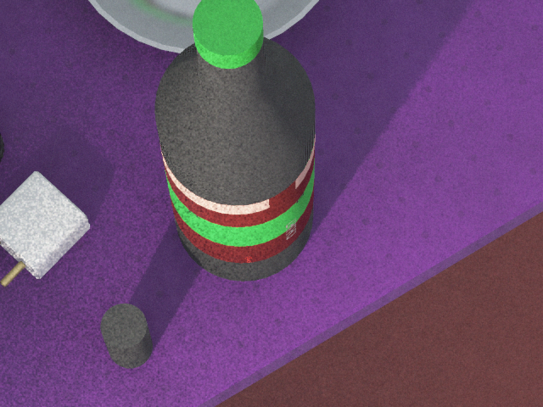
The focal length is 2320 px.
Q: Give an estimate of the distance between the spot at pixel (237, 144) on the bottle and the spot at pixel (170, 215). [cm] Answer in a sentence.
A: They're about 21.8 centimetres apart.
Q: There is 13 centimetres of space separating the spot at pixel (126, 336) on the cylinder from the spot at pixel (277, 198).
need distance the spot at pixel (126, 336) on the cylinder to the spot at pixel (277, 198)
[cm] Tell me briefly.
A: Straight line: 13 centimetres.
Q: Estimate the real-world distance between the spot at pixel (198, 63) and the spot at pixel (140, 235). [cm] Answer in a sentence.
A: I get 26.6 centimetres.
